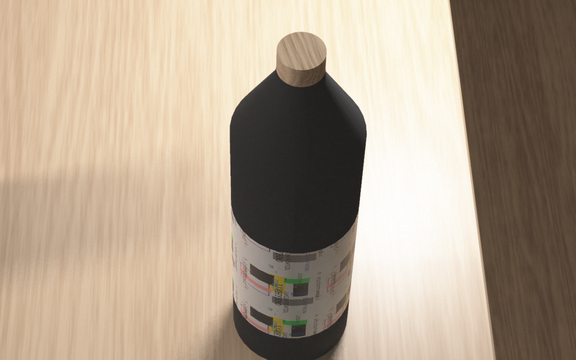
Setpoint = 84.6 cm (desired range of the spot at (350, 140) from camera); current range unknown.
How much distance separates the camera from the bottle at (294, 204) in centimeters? 92.6
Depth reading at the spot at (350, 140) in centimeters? 91.4
